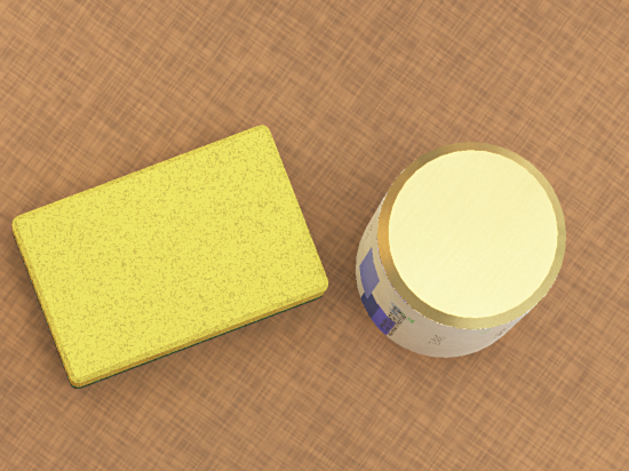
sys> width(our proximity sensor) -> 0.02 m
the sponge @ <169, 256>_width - 0.08 m
